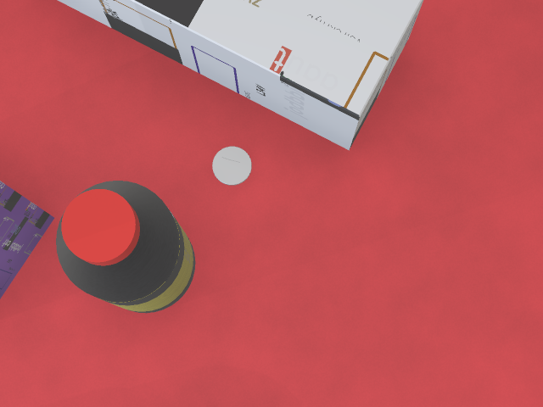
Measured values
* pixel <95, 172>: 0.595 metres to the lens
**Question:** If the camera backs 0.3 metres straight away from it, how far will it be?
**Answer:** It works out to 0.895 metres.

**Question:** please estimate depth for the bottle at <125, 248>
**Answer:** The depth is 0.429 metres.

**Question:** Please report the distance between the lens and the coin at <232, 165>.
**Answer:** The depth is 0.593 metres.

